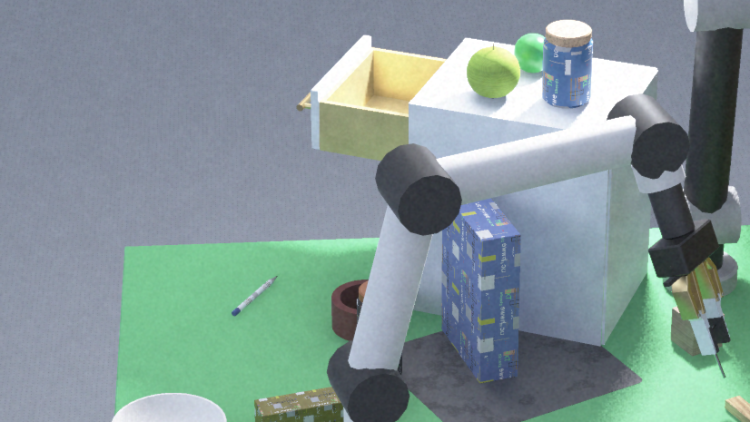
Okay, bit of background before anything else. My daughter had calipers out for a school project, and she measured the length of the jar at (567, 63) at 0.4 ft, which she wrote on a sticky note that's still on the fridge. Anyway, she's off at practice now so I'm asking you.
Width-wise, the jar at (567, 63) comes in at 0.2 ft.
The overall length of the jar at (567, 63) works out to 0.4 ft.
